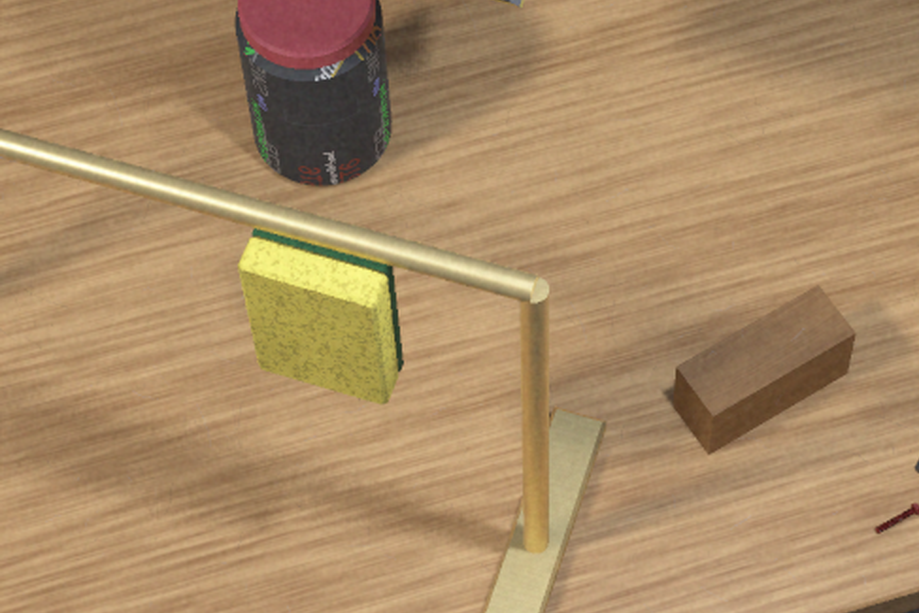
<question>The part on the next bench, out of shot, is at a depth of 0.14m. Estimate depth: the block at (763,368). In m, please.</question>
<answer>Approximately 1.5m.</answer>
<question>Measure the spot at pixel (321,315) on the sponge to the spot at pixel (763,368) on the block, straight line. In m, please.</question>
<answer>Approximately 0.31m.</answer>
